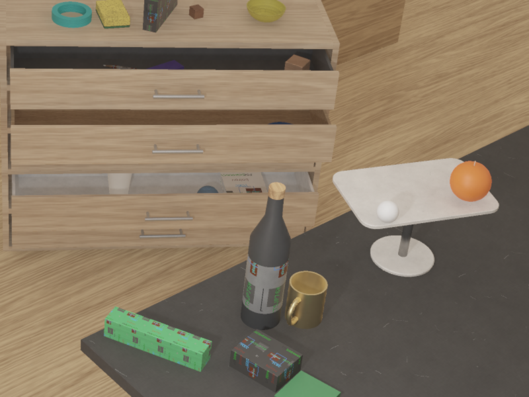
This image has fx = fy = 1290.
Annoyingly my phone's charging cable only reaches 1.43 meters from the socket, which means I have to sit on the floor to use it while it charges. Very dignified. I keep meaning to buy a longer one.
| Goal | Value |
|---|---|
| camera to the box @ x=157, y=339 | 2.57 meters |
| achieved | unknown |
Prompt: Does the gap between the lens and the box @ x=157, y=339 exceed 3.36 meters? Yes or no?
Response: no

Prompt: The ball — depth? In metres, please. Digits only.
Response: 2.43

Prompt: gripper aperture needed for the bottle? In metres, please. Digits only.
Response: 0.07

